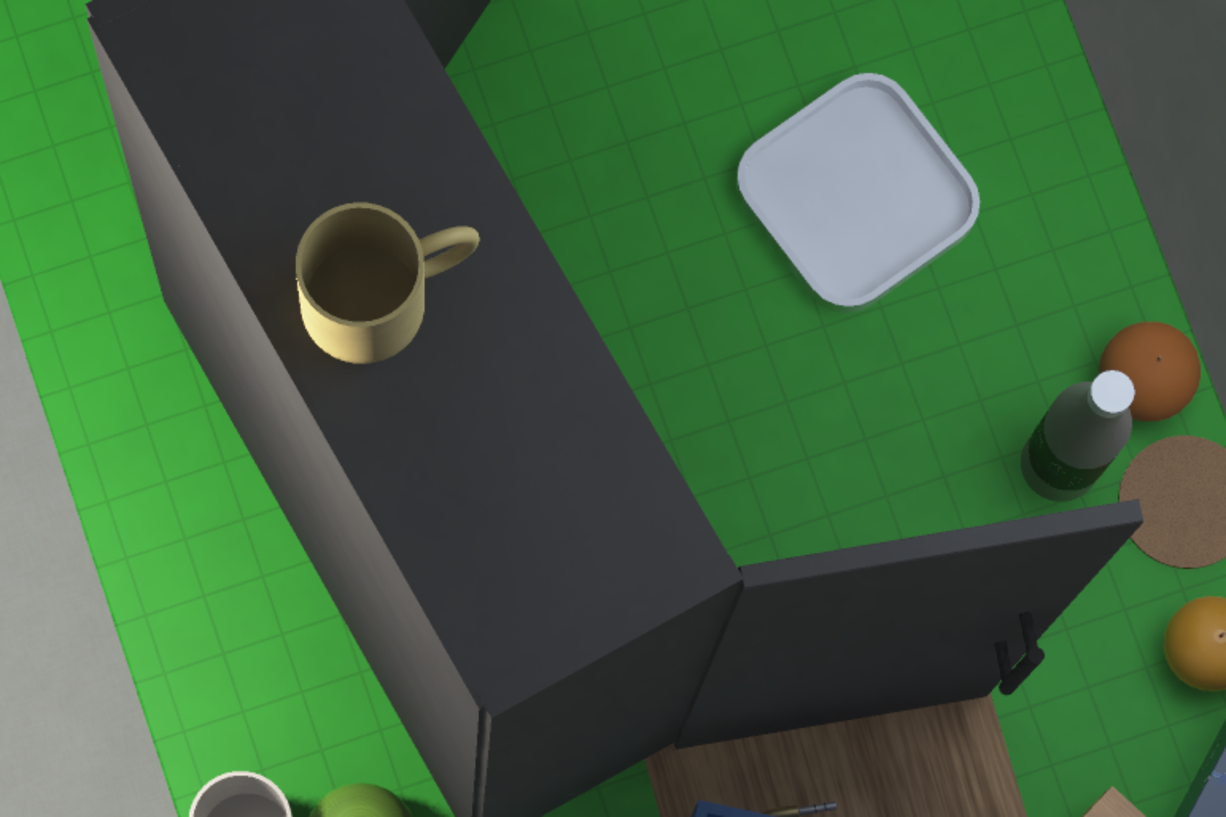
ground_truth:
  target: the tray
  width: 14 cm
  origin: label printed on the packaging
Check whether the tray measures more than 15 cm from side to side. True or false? false
